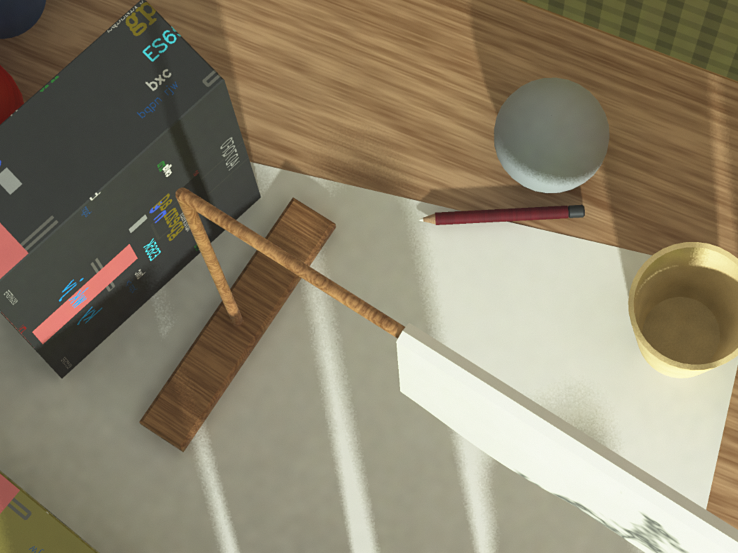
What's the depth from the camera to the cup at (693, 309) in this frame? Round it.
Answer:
Approximately 51 in.
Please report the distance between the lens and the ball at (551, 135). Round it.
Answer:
I'd estimate 49 in.
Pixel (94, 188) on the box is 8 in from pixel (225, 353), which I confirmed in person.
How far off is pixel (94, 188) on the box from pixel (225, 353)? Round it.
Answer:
The stated value is 8 in.
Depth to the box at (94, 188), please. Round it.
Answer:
The camera is 41 in from the box at (94, 188).
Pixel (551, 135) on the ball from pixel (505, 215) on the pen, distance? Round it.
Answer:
It comes to 3 in.
